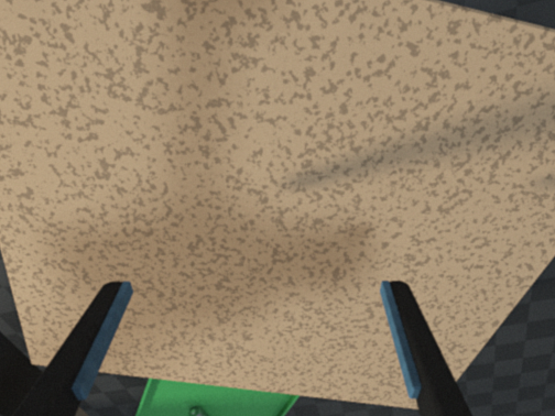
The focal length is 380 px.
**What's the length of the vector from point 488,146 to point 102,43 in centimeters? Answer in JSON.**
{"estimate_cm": 13.9}

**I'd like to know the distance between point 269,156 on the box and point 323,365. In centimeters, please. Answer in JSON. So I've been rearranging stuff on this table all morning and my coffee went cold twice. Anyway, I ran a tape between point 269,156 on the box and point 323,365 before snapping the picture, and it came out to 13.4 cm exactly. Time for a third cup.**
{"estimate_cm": 13.4}

